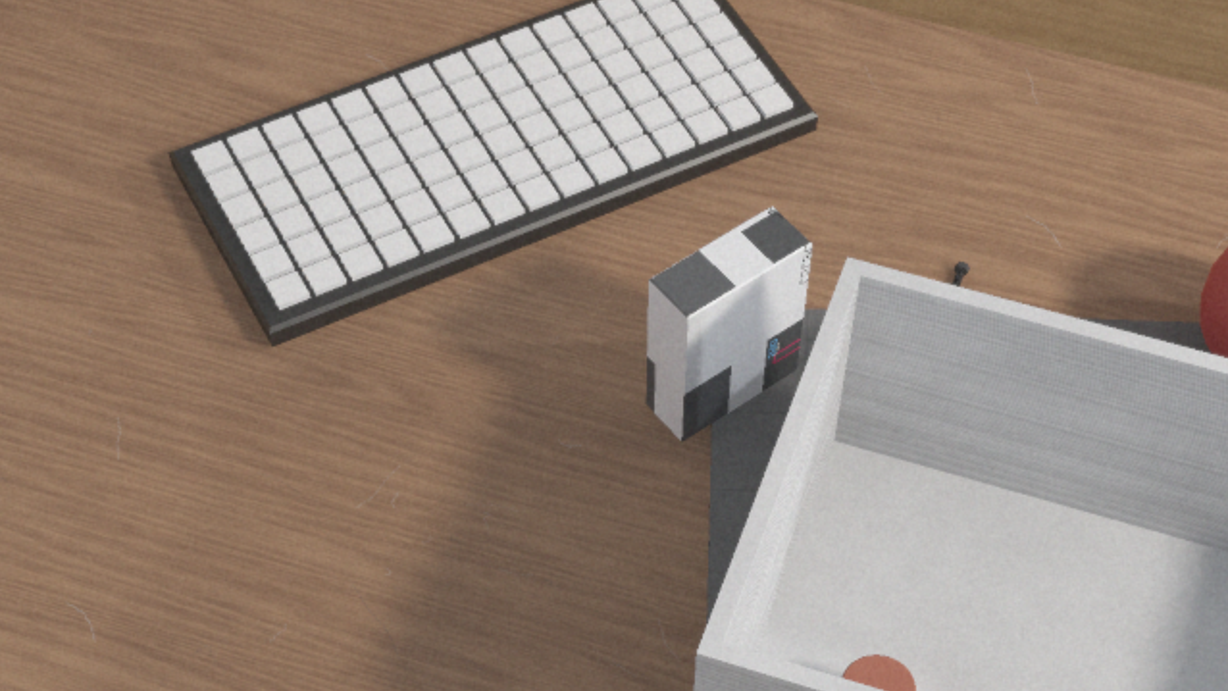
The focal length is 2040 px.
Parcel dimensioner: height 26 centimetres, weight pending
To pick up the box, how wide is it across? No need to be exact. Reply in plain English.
Edge to edge, the box spans 8 centimetres.
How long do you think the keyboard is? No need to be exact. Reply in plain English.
Along its longest axis, the keyboard measures 30 centimetres.
